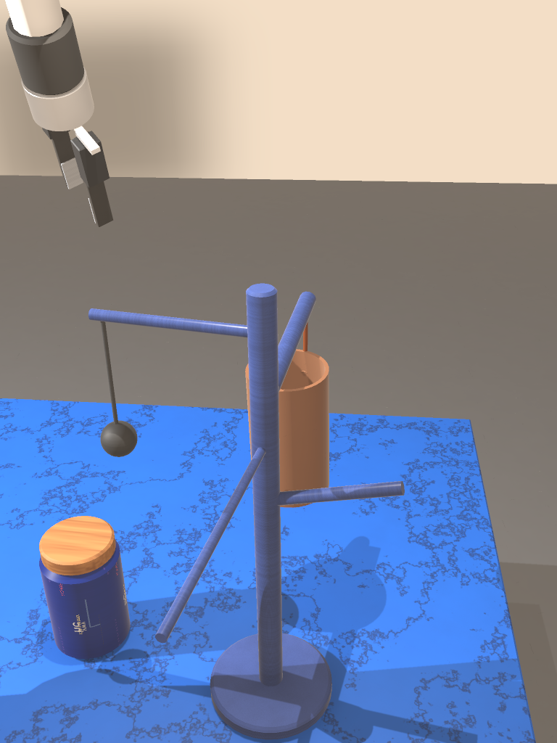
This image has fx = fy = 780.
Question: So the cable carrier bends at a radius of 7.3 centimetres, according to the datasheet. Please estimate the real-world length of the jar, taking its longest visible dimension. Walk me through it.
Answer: Depth ≈ 68.2 cm
Endpoints: (73, 517), (93, 657)
Span in pixels = √((93 - 73)² + (657 - 517)²) = 141 px
Actual span = depth · span in pixels / focal length = 68.2 · 141 / 780 = 12.3 cm
